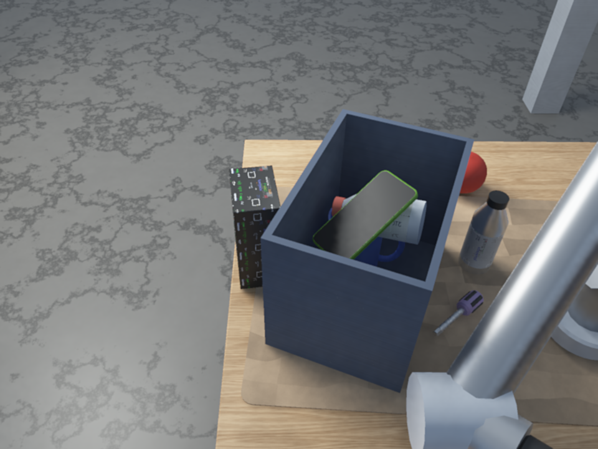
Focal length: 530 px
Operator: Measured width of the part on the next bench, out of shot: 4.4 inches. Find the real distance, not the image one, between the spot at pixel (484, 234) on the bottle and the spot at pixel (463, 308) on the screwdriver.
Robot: 4.7 inches
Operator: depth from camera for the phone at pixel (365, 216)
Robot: 27.9 inches
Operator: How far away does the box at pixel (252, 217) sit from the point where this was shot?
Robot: 28.7 inches
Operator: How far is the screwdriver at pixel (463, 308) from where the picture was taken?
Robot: 31.2 inches
